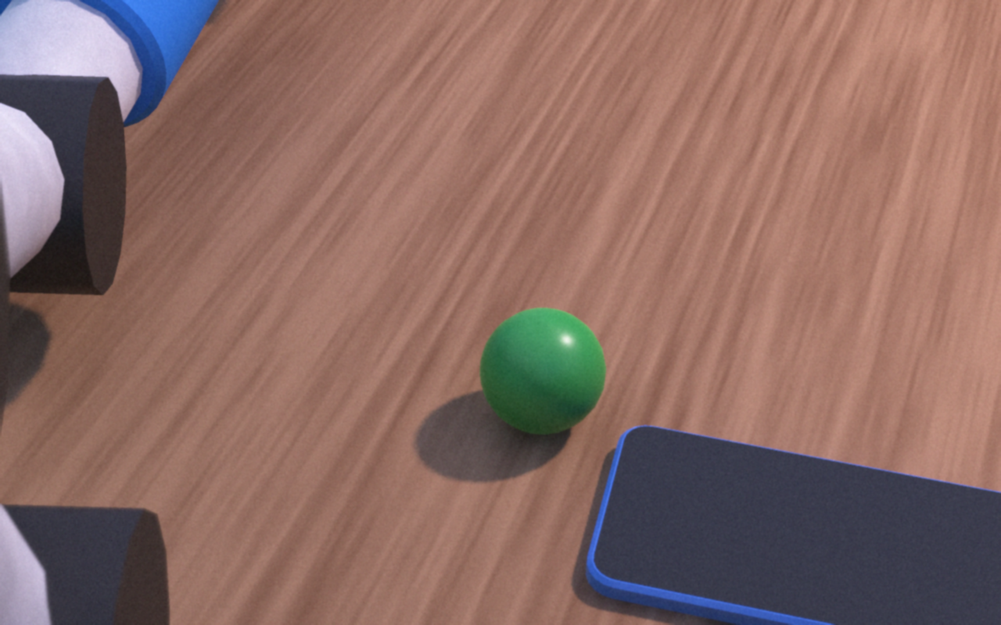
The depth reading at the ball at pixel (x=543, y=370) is 574 millimetres.
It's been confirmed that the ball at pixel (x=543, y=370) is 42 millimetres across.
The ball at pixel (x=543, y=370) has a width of 42 millimetres.
